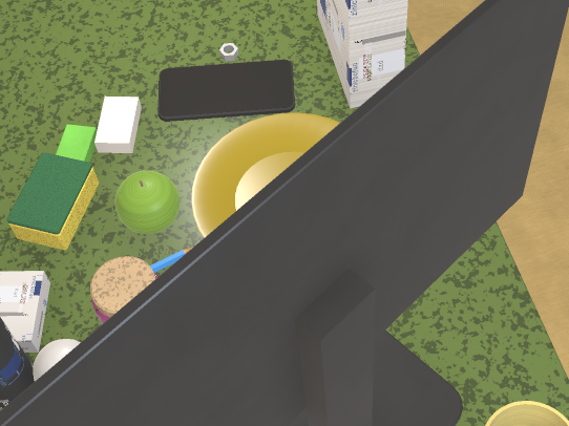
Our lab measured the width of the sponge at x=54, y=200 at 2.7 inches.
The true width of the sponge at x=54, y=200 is 2.7 inches.
